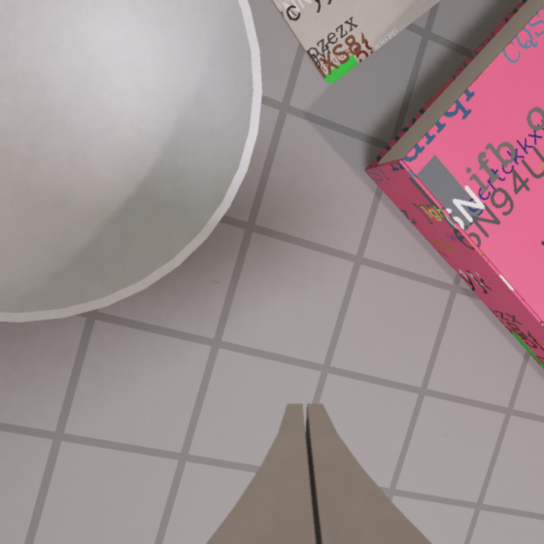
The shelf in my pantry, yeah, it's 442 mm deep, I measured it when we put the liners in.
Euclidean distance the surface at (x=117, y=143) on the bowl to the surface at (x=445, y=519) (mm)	229
